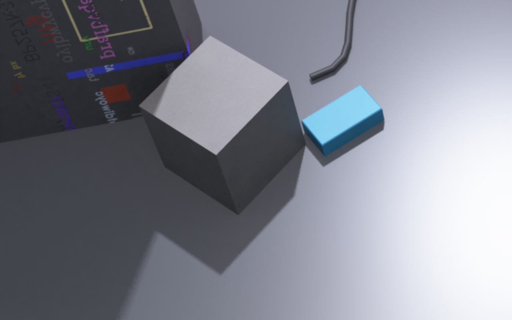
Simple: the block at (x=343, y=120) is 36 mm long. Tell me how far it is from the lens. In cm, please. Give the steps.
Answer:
Physical size = 3.6 cm (your figure)
Edge pixels: (311, 139), (374, 100)
Size in pixels = sqrt((374 - 311)^2 + (139 - 100)^2) = 74 px
Focal length: about 1470 px
Distance from the camera = focal length * physical size / size in pixels = 1470 * 3.6 / 74 = 71.5 cm
